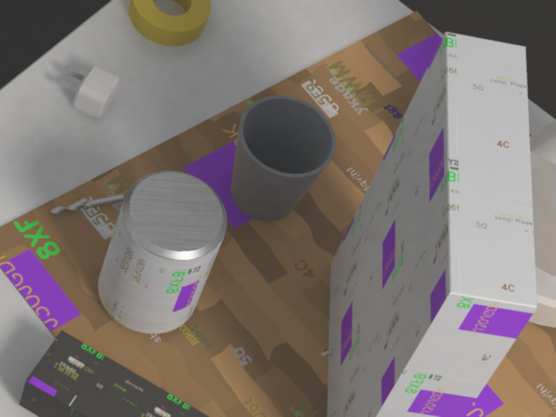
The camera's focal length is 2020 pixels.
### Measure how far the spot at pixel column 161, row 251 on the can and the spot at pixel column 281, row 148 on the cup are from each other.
About 0.21 meters.

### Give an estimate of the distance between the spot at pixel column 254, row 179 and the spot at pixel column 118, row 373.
About 0.19 meters.

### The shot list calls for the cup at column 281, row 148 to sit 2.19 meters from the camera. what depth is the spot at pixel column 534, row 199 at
About 1.48 meters.

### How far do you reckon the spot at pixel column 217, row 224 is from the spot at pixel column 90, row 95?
About 0.2 meters.

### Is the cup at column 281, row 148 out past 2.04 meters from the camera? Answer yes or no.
No.

